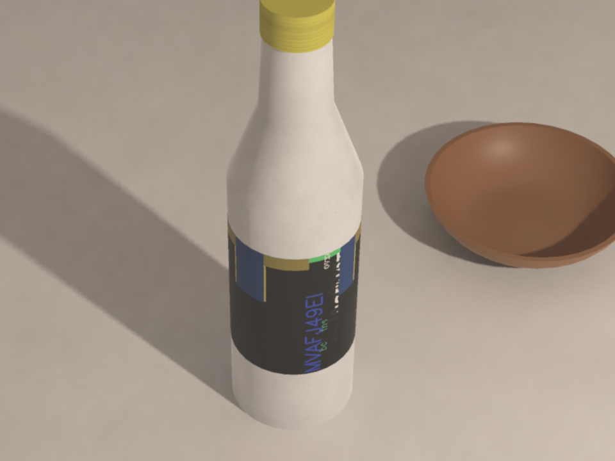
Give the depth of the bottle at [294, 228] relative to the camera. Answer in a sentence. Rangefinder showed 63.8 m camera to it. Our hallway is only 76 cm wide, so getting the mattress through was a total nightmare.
Roughly 63.8 cm. The 63.8 m figure must have the wrong number or unit.
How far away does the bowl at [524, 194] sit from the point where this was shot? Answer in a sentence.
The bowl at [524, 194] sits about 85.2 cm away.
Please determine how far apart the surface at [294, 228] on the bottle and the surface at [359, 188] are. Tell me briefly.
Roughly 3.5 cm in a straight line.
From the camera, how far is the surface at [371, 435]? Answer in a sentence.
The camera is 72.7 cm from the surface at [371, 435].
